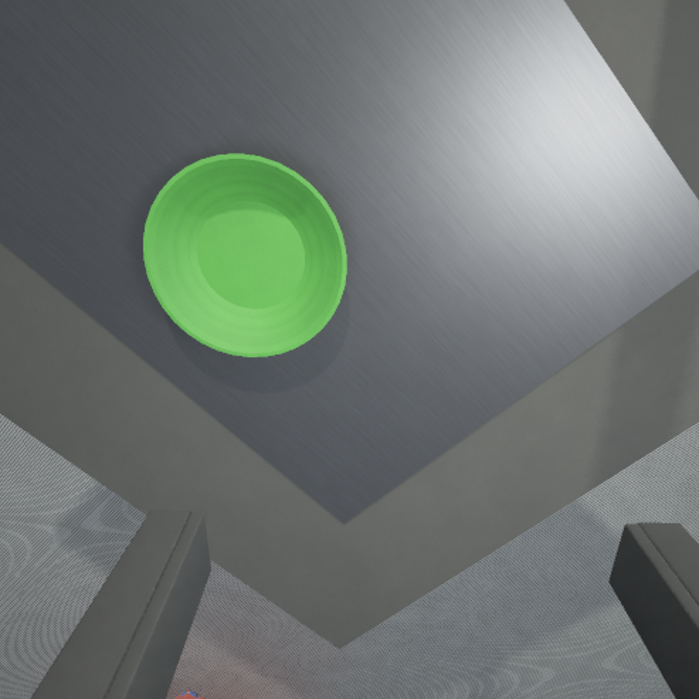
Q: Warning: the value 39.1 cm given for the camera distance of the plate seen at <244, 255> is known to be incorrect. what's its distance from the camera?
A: roughly 37.3 cm
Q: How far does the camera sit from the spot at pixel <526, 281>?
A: roughly 37.8 cm
